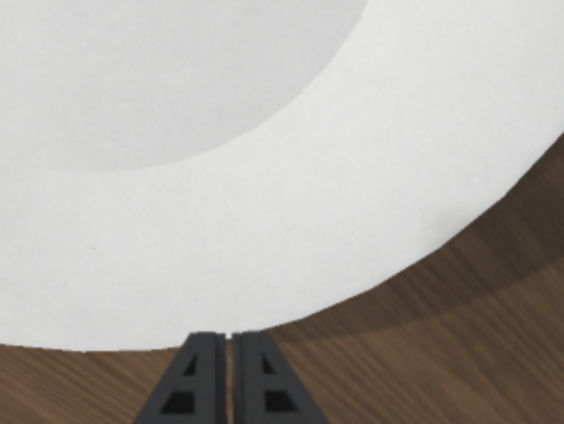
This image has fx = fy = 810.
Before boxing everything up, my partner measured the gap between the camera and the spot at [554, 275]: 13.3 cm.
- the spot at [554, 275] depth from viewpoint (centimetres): 13.3
